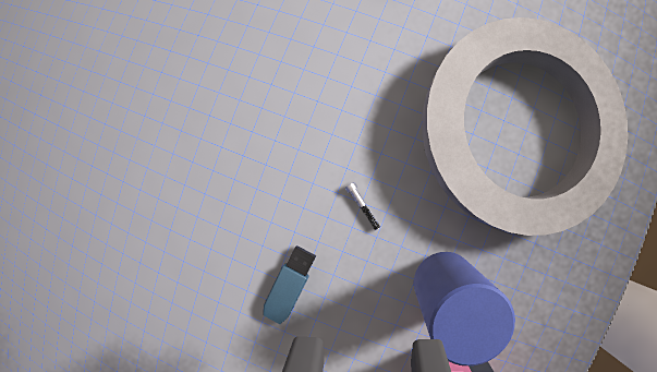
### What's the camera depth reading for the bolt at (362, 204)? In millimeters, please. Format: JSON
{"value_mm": 215}

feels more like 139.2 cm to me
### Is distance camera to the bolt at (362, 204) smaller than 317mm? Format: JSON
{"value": true}

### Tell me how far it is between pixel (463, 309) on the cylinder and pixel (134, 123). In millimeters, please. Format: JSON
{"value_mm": 211}

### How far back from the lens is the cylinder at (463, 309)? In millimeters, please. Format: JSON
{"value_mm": 142}

